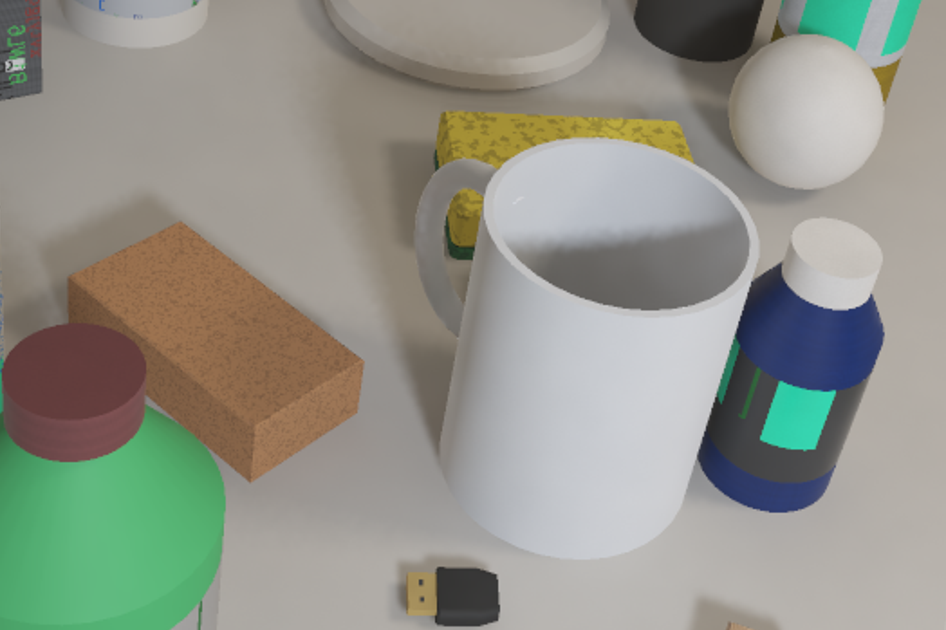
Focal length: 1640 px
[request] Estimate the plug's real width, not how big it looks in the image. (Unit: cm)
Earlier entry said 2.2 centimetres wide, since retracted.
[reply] 1.8 centimetres
